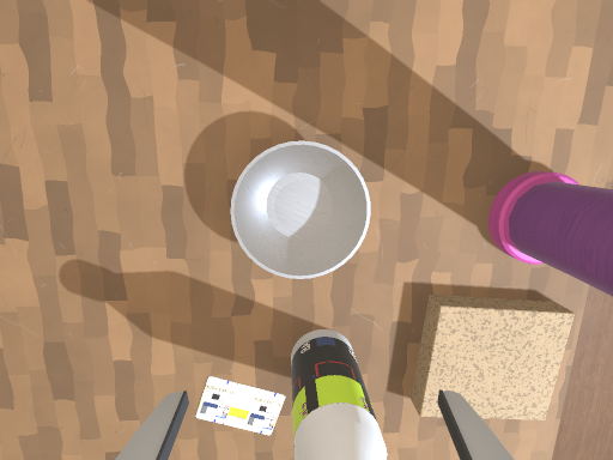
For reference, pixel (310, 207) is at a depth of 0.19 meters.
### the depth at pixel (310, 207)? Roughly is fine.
0.19 meters

